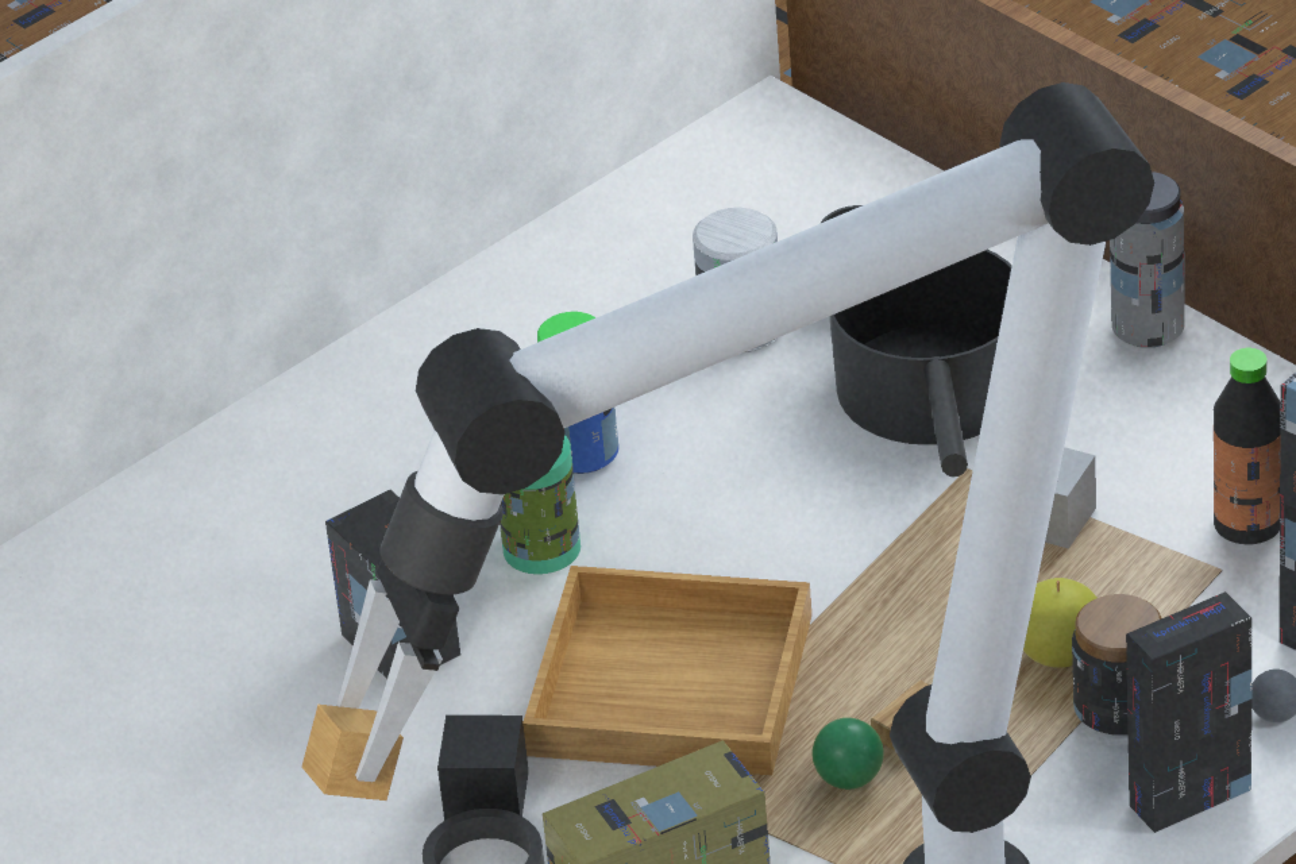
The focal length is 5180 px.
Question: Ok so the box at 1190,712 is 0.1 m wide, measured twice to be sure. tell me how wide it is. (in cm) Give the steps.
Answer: Physical span ≈ 10.0 cm (given)
There's nothing to calculate: the width is 10.0 cm.
